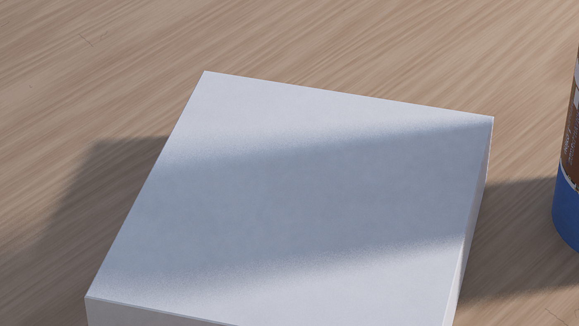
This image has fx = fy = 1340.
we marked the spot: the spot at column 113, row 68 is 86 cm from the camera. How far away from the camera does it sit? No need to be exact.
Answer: The stated value is 86 cm.
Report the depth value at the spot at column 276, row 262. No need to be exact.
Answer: It's 66 cm away.
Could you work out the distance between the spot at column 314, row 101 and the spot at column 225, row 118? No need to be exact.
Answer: 5 cm
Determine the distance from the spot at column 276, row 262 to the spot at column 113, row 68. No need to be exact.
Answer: I get 25 cm.
